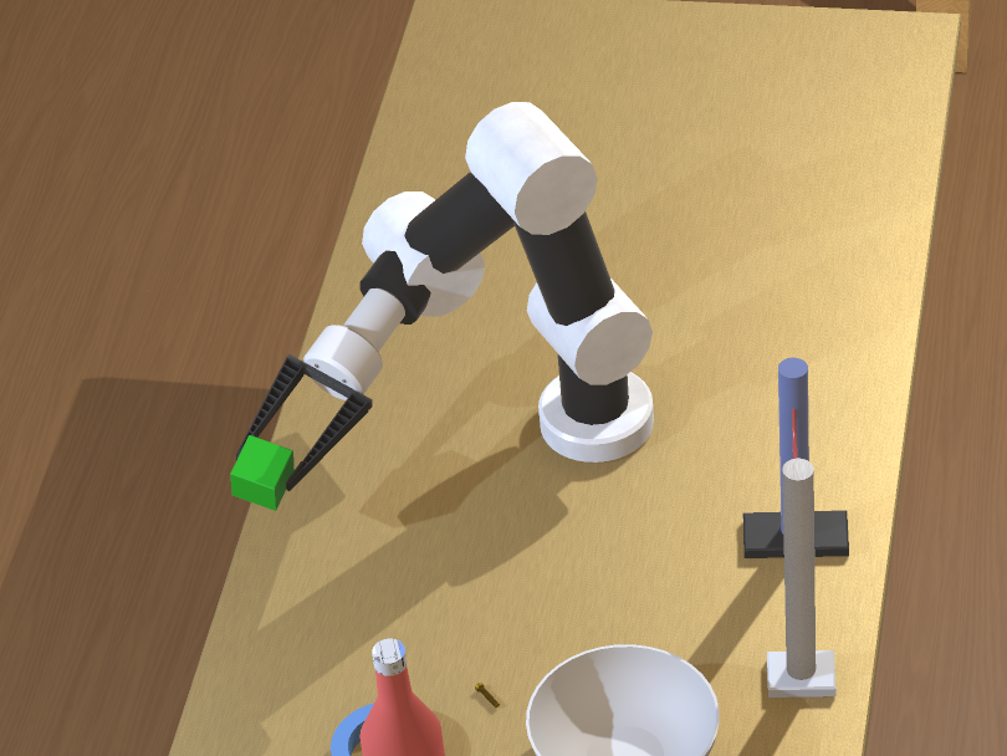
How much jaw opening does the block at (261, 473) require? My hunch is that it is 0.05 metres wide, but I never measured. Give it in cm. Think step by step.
Depth: about 330.3 cm
Edge pixels: (235, 462), (285, 481)
Span in pixels = sqrt((285 - 235)^2 + (481 - 462)^2) = 53 px
Focal length: about 3240 px
Real span = depth * span in pixels / focal length = 330.3 * 53 / 3240 = 5.4 cm
